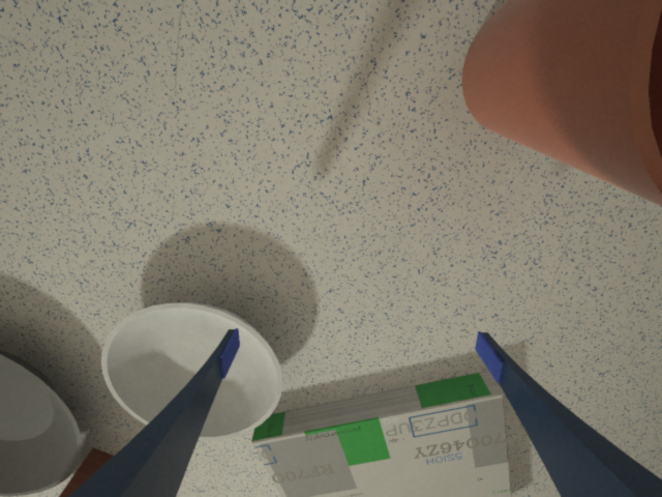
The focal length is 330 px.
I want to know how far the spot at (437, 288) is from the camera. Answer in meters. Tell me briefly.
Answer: Approximately 0.196 m.
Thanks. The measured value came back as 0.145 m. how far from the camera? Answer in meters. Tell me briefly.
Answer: 0.145 m from the camera.
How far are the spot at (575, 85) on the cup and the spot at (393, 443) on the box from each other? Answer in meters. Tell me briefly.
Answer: 0.164 m
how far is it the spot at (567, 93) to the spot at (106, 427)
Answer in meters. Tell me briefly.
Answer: 0.236 m
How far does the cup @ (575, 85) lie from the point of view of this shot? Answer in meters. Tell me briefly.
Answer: That's 0.052 m.
